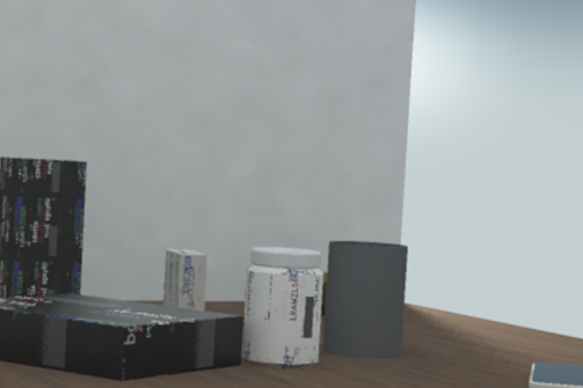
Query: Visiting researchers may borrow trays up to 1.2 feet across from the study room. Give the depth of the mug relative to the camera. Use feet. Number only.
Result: 5.1
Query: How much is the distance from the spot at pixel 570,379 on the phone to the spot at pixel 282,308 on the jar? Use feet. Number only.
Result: 0.9
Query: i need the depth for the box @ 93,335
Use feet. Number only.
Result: 4.4
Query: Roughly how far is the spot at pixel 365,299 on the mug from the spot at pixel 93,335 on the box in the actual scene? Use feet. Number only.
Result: 1.1
